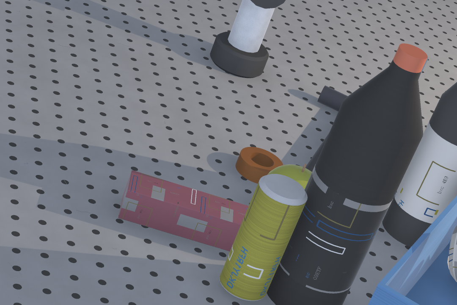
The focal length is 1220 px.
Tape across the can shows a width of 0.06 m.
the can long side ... 0.16 m
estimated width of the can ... 0.06 m
